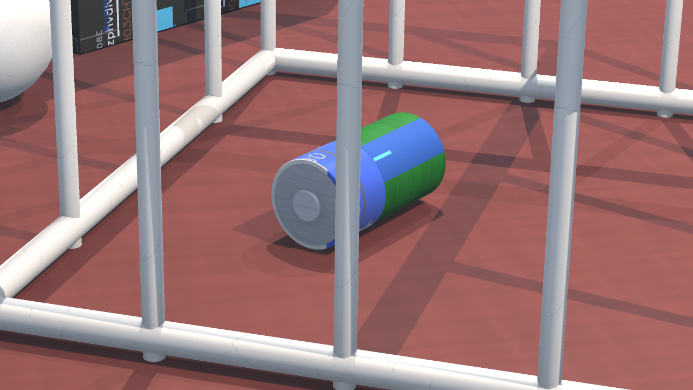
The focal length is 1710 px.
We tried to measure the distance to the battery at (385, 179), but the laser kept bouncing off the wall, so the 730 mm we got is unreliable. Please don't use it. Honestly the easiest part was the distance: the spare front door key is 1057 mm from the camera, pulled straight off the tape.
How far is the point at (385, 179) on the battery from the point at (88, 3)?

202 mm

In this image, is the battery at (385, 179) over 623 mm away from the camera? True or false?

false

